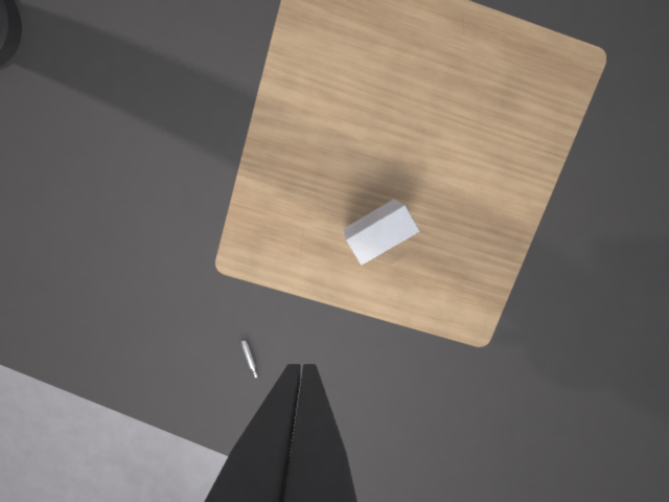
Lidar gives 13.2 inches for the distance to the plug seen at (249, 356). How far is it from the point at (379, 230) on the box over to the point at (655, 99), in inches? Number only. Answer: 9.4
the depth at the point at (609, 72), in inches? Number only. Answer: 11.7
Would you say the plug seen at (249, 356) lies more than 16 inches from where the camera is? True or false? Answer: False.
